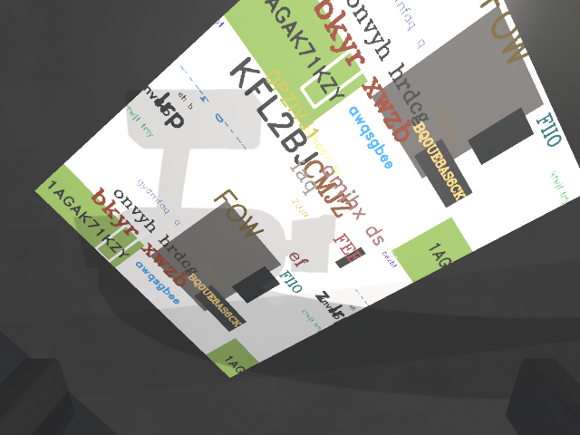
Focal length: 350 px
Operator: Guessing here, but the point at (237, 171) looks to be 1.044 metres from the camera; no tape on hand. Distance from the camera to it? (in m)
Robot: Approximately 0.227 metres.
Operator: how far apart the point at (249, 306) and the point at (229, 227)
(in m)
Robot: Approximately 0.068 metres.
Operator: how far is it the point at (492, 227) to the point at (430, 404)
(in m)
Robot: Approximately 0.169 metres.
